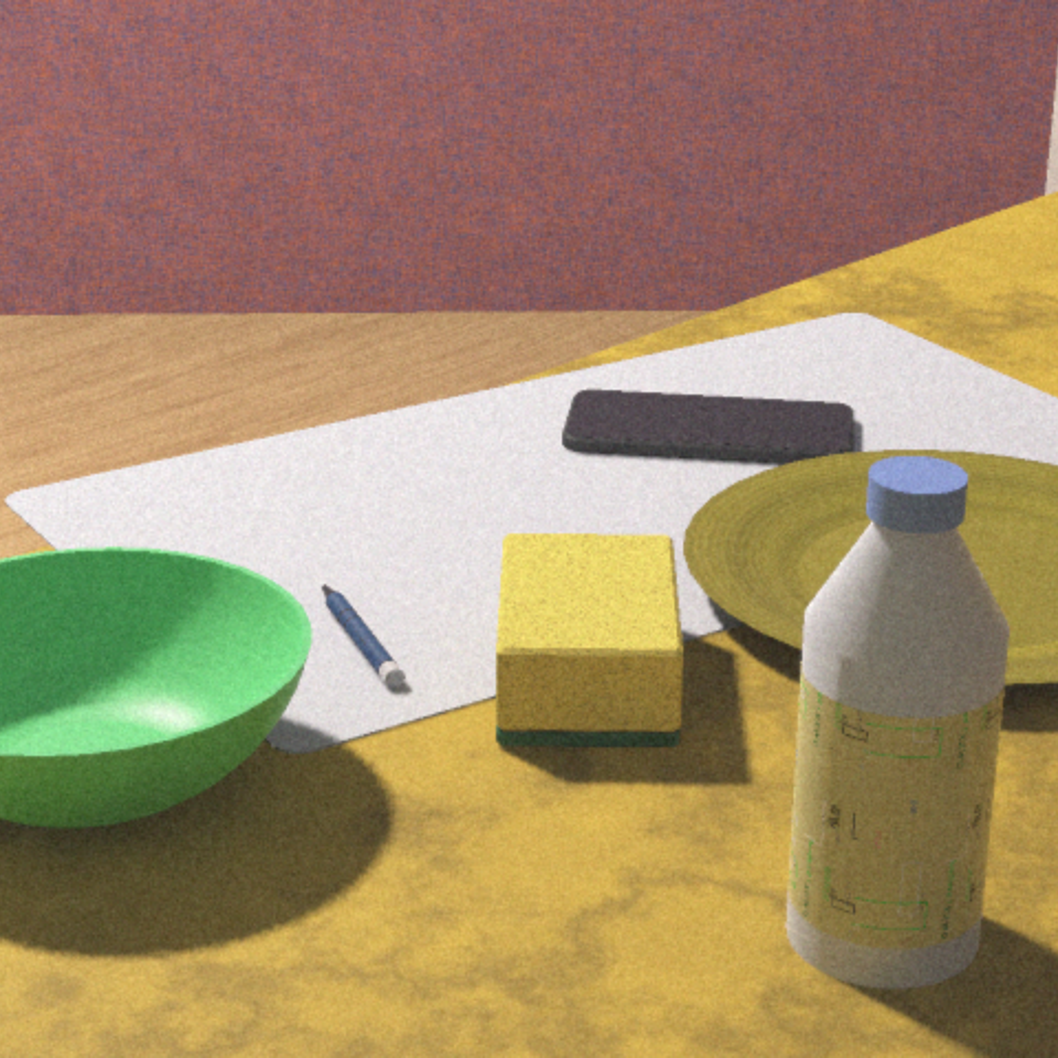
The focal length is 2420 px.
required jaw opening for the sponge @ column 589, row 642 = 7 cm
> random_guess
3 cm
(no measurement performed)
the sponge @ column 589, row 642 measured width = 7 cm
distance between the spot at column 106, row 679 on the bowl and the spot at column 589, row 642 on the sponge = 19 cm
